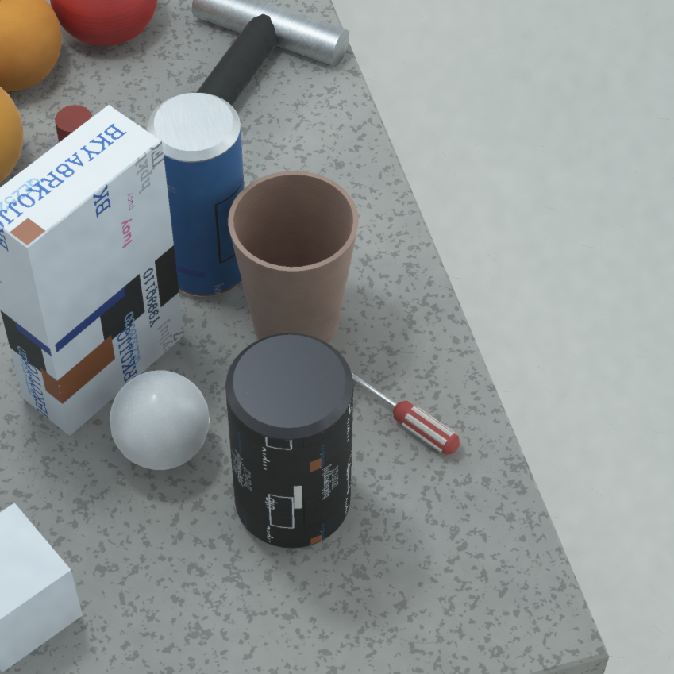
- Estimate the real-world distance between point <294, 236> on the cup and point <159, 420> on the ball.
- 6 inches.
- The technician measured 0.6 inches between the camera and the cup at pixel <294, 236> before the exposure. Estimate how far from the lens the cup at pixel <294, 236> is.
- Roughly 39.9 inches. The 0.6 inches figure must have the wrong number or unit.
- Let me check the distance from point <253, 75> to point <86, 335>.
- 11.3 inches.
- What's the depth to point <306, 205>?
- 39.1 inches.
